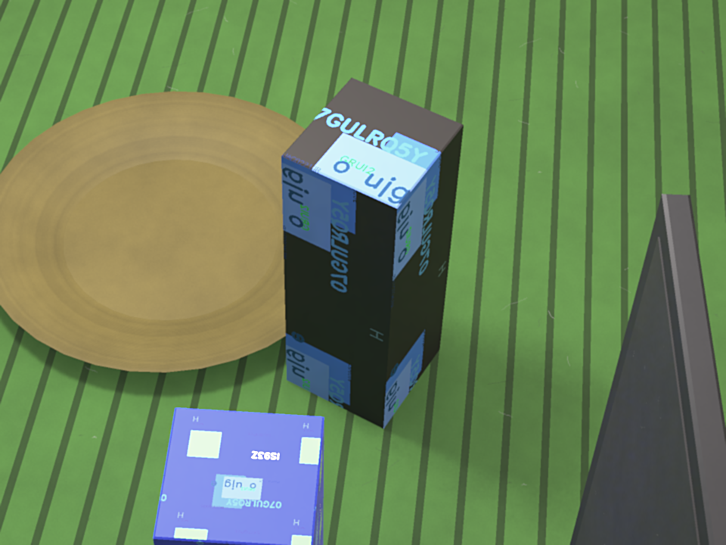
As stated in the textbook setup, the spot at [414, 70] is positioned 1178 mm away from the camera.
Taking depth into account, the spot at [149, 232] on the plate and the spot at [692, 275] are 685 mm apart.
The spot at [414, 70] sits 1178 mm from the camera.
